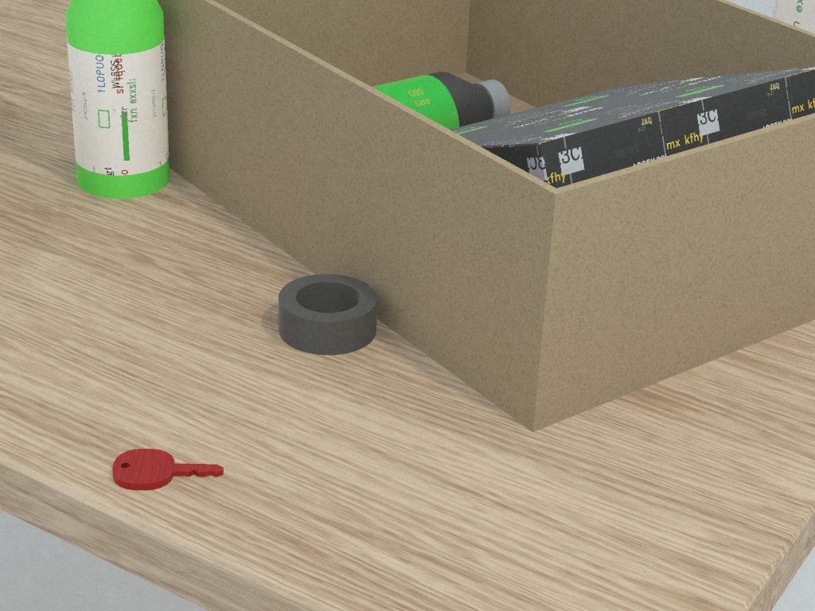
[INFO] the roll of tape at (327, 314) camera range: 75.1 centimetres
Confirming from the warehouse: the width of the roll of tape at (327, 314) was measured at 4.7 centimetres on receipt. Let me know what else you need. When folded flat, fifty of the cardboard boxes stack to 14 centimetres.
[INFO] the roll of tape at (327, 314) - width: 4.7 centimetres
